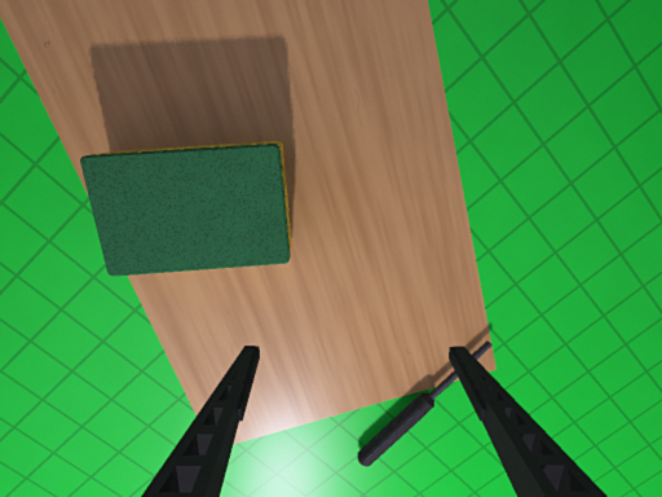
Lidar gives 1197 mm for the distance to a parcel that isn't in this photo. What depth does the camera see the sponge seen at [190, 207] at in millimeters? Approx. 197 mm
